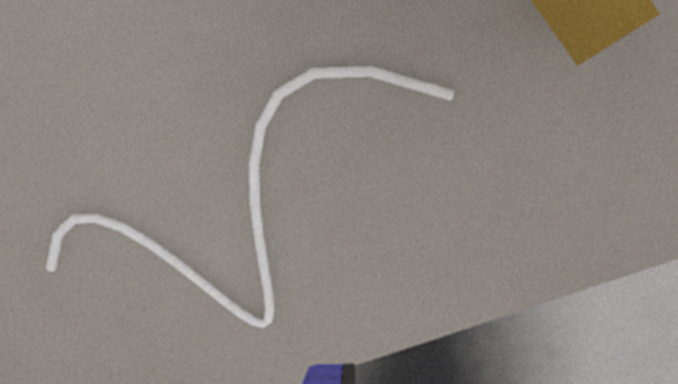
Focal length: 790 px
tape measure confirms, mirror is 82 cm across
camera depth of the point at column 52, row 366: 50 cm
